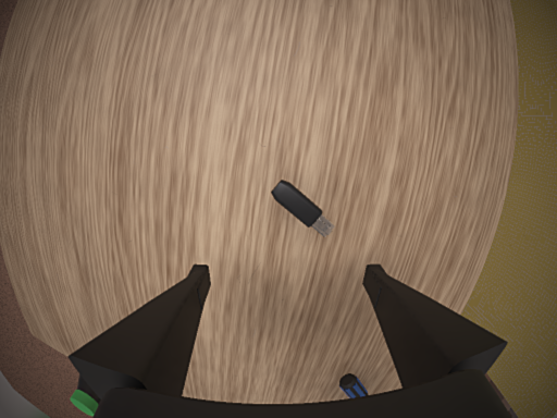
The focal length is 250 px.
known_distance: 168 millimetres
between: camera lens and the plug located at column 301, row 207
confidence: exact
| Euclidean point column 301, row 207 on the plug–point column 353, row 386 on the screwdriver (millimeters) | 205 |
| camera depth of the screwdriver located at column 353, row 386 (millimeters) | 209 |
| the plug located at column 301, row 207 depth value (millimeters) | 168 |
